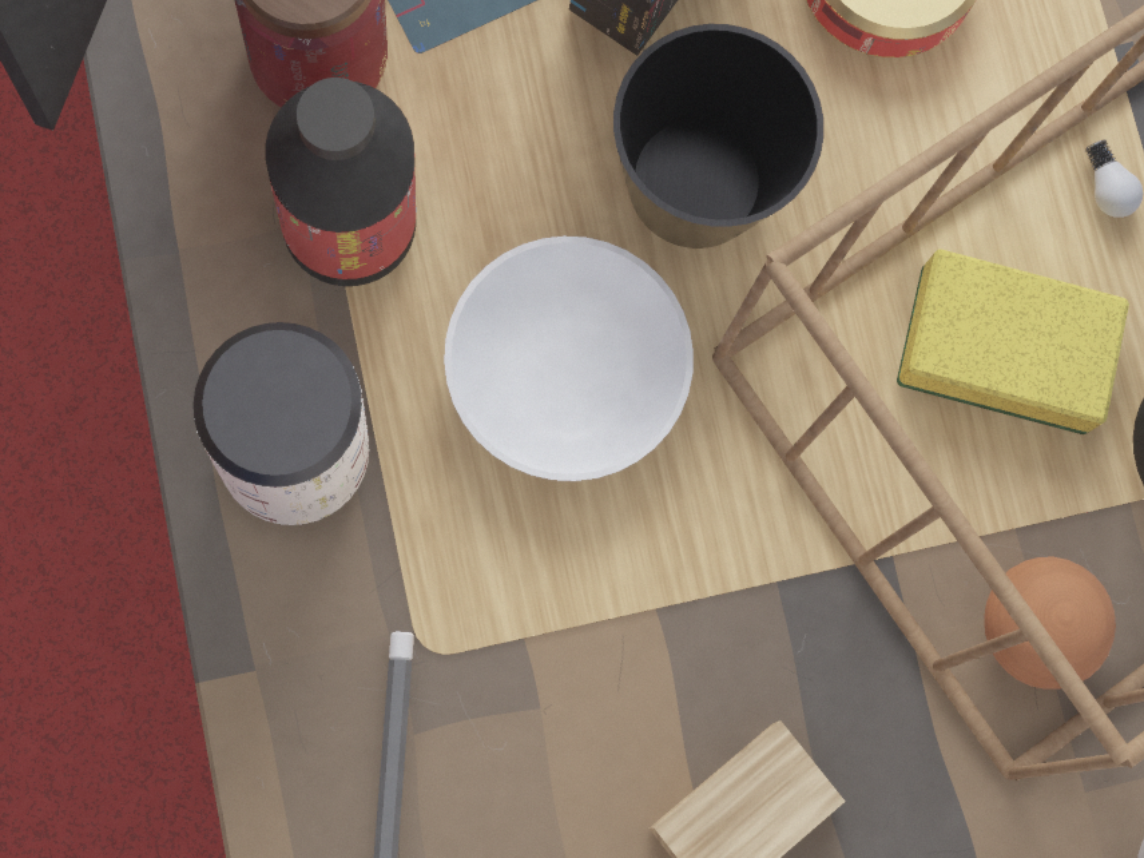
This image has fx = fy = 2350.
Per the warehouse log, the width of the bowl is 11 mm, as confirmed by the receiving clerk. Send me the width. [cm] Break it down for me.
11 mm can't be right, so I'll go by the picture.
Depth ≈ 103.8 cm
Opposite edges: (459, 413), (677, 304)
Span in the image = sqrt((677 - 459)^2 + (413 - 304)^2) = 244 px
True span = depth * span in the image / focal length = 103.8 * 244 / 2350 = 10.8 cm
